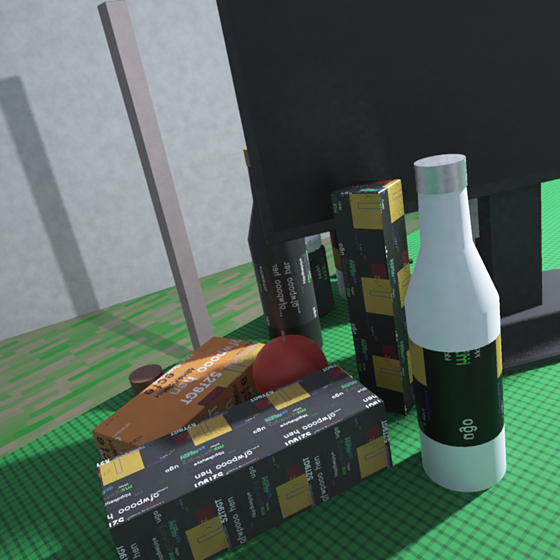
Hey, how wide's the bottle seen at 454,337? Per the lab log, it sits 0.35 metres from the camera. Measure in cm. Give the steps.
Distance from the camera = 35.0 cm, as given
Edge pixels: (407, 328), (499, 318)
Size in pixels = √((499 − 407)² + (328 − 318)²) = 93 px
Focal length ≈ 540 px
Actual size = distance from the camera × size in pixels / focal length = 35.0 × 93 / 540 = 6.0 cm
